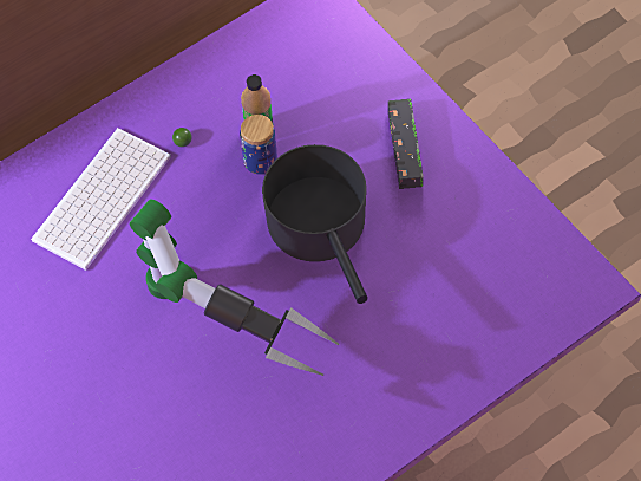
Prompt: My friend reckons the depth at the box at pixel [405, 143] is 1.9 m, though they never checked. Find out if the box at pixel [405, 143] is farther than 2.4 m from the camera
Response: Yep

